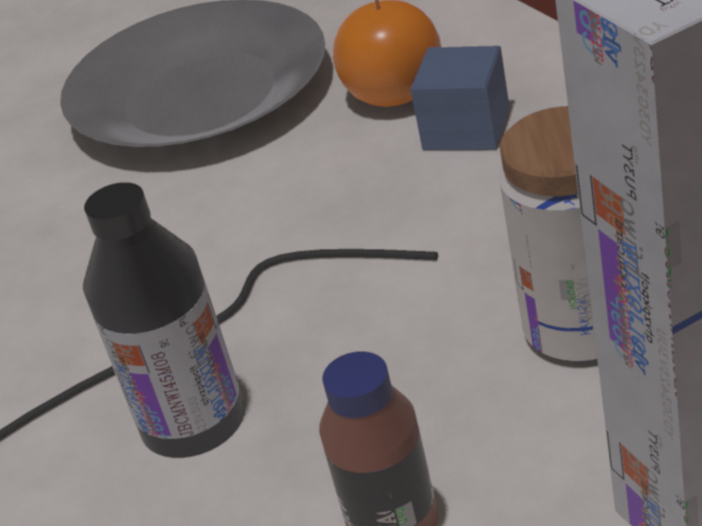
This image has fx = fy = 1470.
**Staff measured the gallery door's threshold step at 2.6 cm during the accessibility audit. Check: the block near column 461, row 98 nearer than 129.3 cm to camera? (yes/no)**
yes

